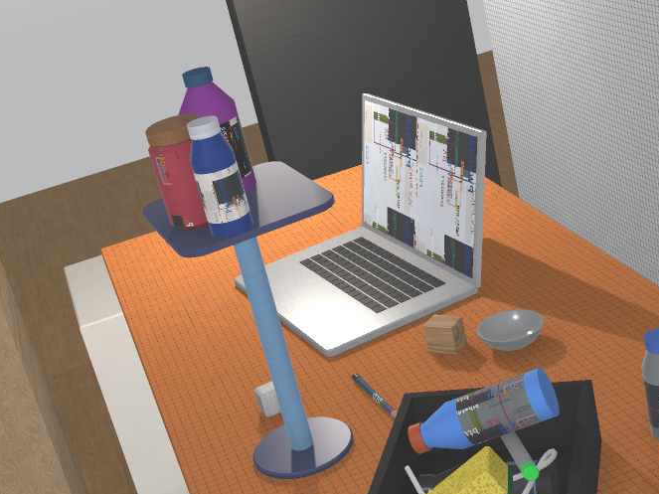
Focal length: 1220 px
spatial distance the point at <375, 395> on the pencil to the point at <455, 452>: 0.6 feet
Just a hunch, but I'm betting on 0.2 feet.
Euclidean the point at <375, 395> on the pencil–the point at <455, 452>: 0.6 feet
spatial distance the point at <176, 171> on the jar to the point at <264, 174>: 0.5 feet
